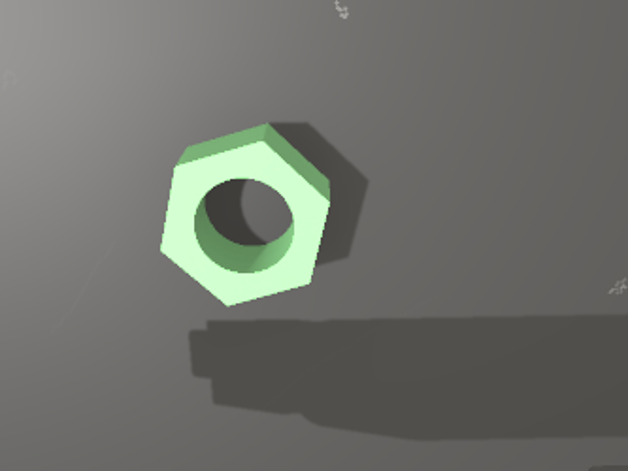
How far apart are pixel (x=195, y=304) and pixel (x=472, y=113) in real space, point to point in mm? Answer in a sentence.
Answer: The 3D distance between pixel (x=195, y=304) and pixel (x=472, y=113) comes to 77 mm.
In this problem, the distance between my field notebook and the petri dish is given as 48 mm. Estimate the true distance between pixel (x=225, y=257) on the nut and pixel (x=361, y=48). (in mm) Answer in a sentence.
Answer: Taking depth into account, pixel (x=225, y=257) on the nut and pixel (x=361, y=48) are 53 mm apart.
